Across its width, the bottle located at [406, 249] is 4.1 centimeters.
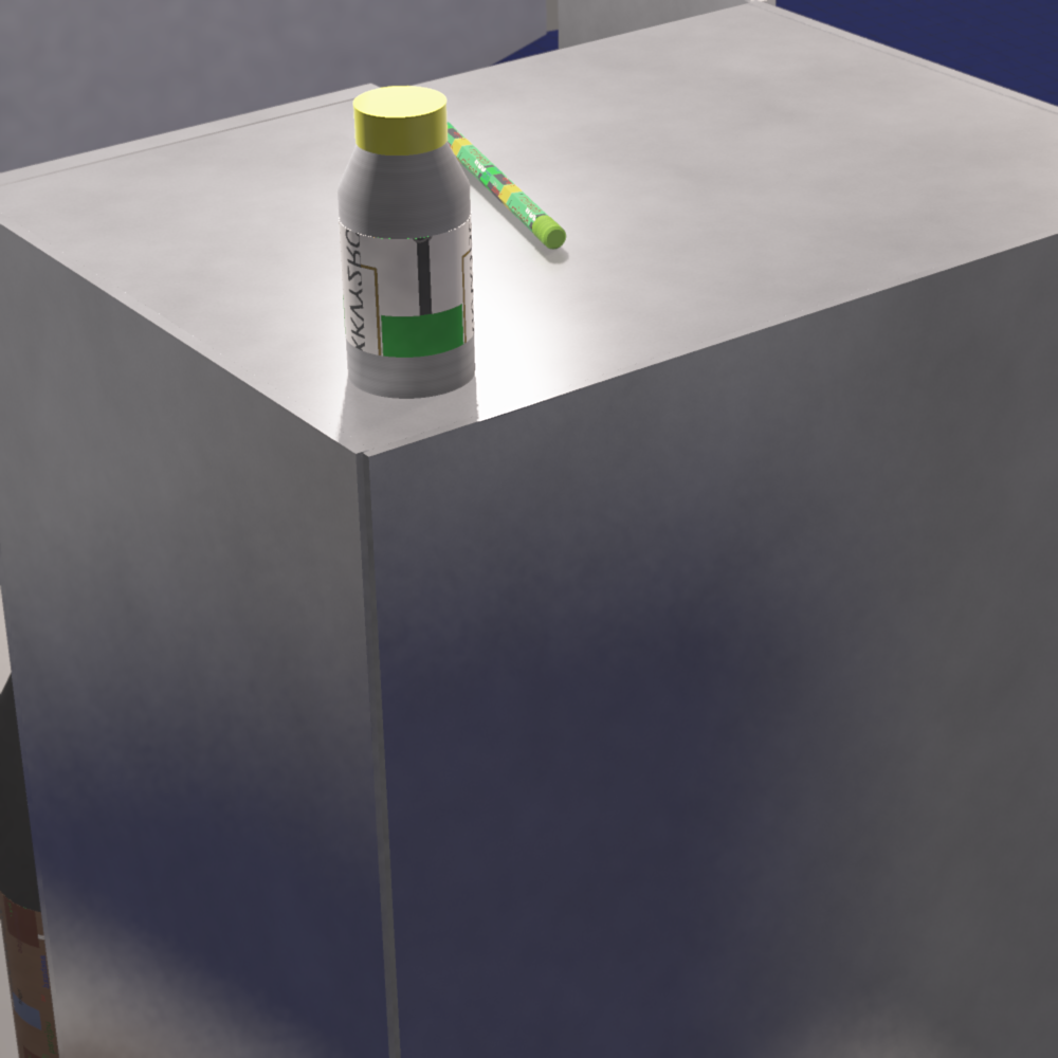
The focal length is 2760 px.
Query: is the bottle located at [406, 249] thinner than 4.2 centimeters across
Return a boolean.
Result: True
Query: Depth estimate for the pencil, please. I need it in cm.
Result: About 101.5 centimeters
